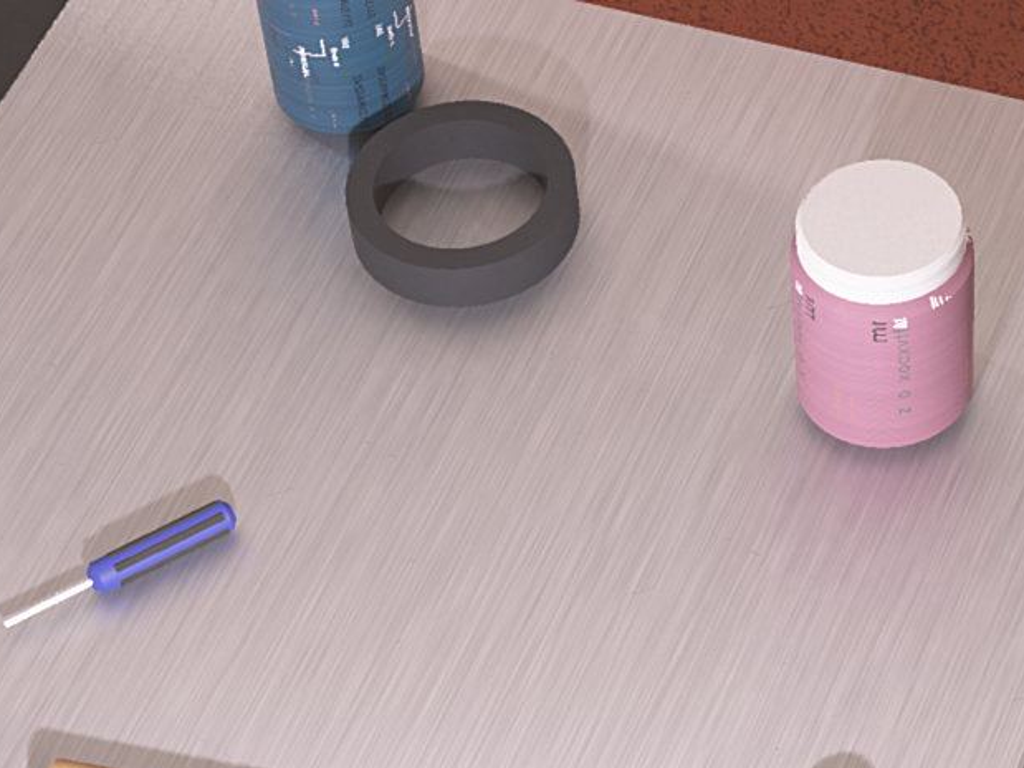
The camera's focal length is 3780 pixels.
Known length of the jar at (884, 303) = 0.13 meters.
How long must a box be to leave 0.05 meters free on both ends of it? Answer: 0.23 meters.
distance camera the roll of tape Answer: 1.76 meters.
